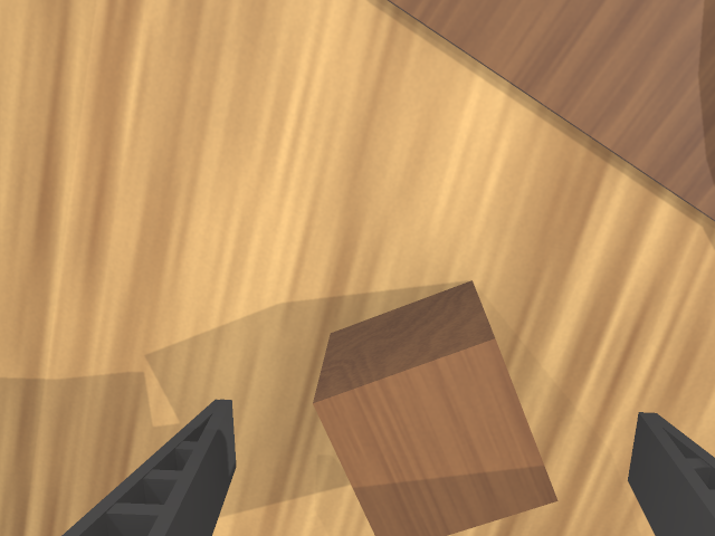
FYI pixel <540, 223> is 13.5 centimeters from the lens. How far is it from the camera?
13.5 centimeters
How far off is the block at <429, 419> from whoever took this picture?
11.2 centimeters
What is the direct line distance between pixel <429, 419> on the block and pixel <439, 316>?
2.2 centimeters
